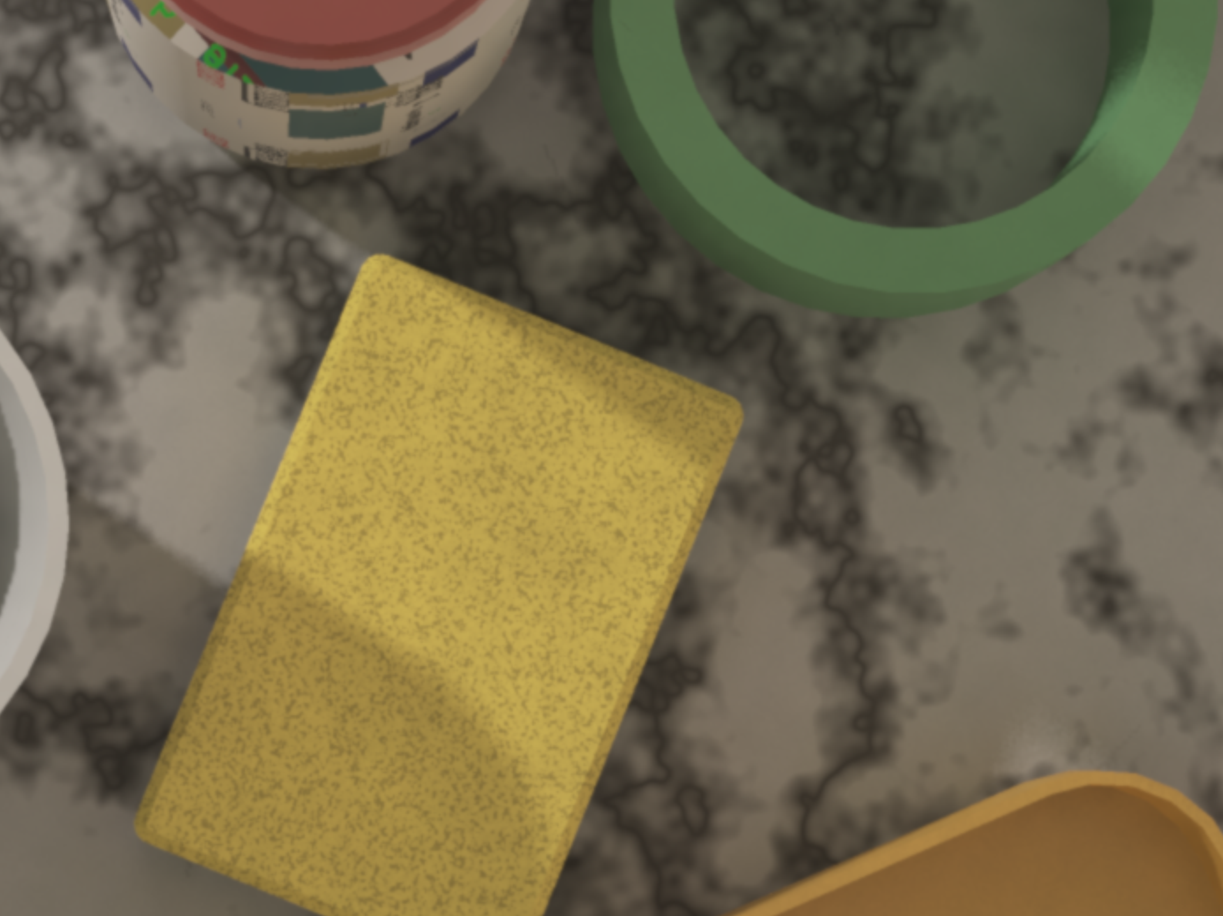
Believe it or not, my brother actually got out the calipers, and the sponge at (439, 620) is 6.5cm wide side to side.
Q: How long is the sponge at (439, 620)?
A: 10cm.
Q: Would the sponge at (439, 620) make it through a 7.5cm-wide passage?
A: Yes.
